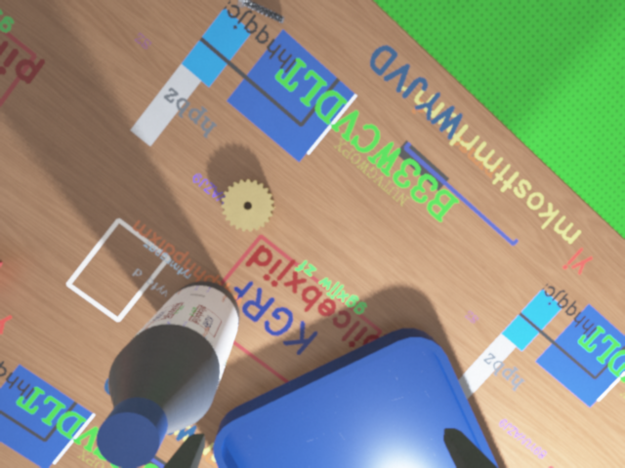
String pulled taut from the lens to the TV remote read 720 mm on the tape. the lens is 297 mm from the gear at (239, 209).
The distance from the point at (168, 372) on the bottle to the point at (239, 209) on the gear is 133 mm.
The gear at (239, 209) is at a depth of 297 mm.
